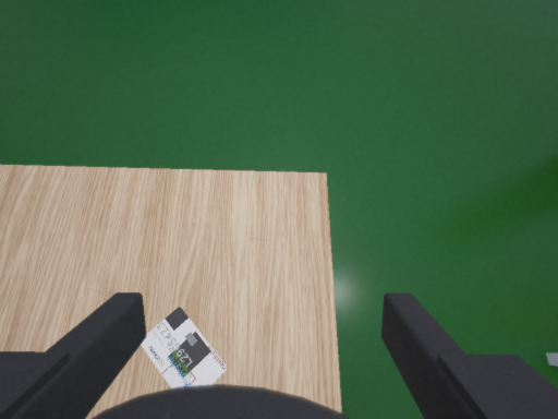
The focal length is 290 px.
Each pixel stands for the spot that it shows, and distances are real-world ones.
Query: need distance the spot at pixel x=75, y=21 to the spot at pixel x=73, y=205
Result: 1768 mm
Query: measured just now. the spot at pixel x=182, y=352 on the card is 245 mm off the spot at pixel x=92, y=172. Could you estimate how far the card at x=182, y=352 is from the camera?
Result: 295 mm
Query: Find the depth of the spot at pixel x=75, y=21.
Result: 1477 mm
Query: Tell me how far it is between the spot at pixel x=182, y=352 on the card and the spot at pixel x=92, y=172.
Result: 245 mm
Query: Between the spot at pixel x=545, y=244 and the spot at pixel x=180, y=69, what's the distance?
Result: 1790 mm
